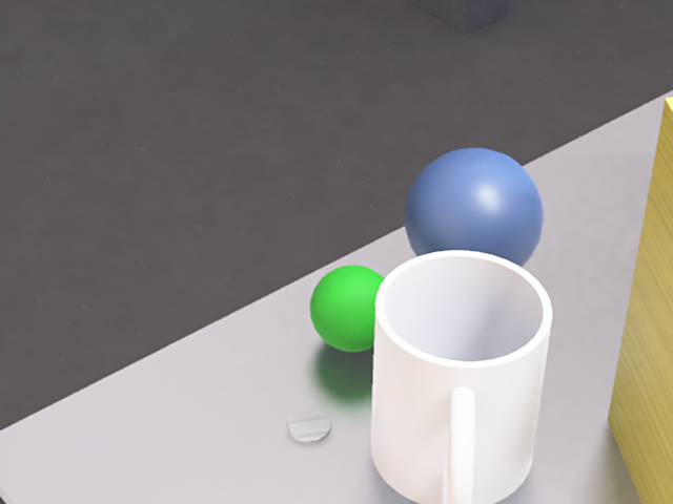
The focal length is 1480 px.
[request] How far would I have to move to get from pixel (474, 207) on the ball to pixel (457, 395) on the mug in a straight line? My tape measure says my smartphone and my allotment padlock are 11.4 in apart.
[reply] 5.4 in
